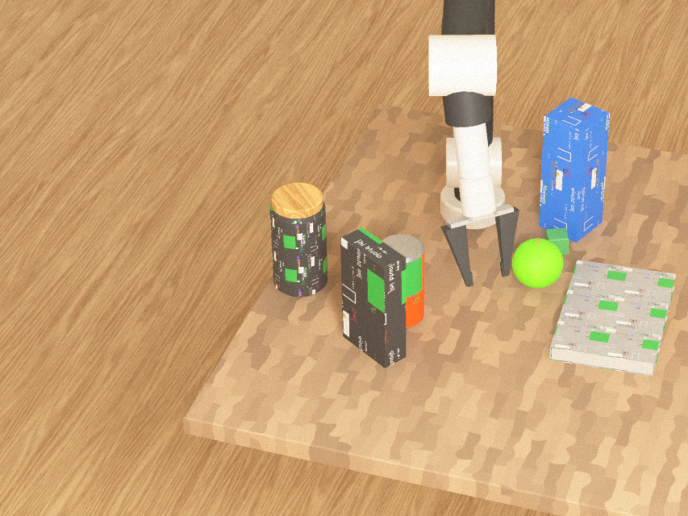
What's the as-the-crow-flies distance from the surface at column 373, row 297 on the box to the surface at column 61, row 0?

2.8 m

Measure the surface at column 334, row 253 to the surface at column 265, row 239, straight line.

1.42 m

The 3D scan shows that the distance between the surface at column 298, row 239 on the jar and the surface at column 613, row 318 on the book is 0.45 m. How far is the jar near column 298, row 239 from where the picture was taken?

2.74 m

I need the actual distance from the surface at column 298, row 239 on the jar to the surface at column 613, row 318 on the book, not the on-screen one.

0.45 m

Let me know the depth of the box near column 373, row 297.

2.62 m

